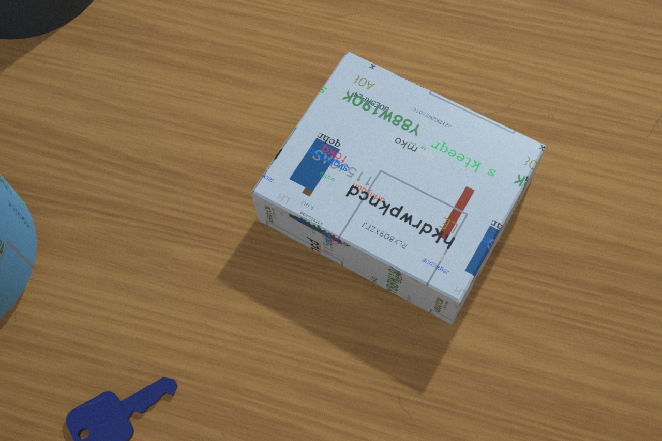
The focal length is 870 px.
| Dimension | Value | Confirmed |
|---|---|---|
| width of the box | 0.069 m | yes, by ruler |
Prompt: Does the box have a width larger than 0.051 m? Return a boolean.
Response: True

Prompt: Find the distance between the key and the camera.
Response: 0.249 m.

